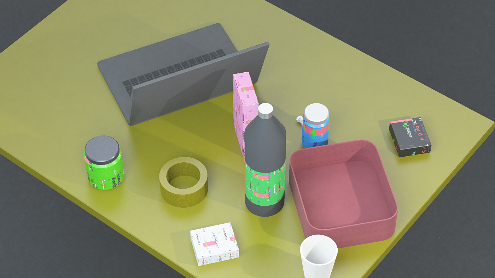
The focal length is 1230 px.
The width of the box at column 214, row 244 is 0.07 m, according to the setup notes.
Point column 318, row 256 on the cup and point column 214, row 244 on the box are 0.17 m apart.
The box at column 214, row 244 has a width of 0.07 m.
